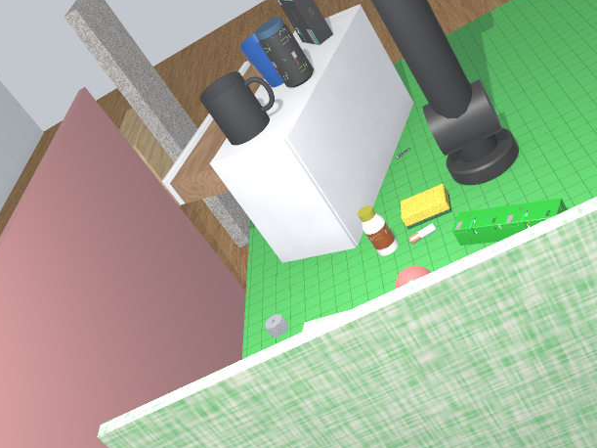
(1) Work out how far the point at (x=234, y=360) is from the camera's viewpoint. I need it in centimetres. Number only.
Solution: 217.1
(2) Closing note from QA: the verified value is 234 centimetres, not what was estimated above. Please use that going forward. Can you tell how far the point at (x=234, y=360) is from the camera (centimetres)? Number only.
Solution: 234
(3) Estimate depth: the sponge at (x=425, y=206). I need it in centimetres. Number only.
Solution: 155
